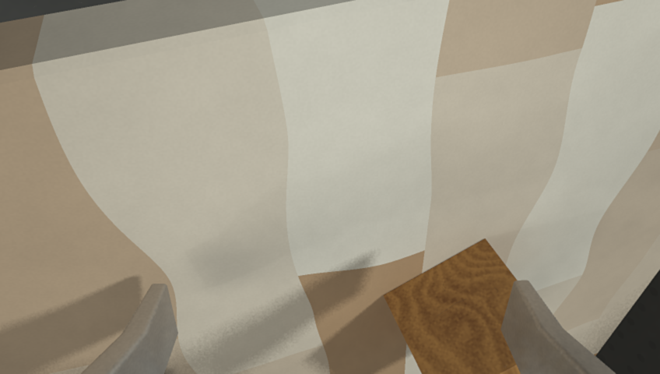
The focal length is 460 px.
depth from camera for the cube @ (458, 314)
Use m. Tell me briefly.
The cube @ (458, 314) sits about 0.175 meters away.
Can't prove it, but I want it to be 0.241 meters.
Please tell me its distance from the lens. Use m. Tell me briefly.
I'd estimate 0.175 meters.
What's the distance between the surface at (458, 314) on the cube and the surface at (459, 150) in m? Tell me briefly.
Somewhere around 0.066 meters.
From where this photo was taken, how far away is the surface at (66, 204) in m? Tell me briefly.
Its depth is about 0.114 meters.
